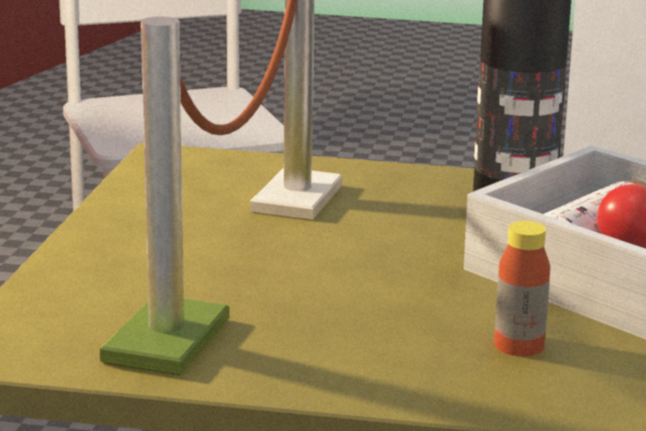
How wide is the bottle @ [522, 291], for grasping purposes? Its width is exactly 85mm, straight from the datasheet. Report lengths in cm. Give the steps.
Actual size = 8.5 cm (your figure)
No estimate is needed, so the answer is 8.5 cm.
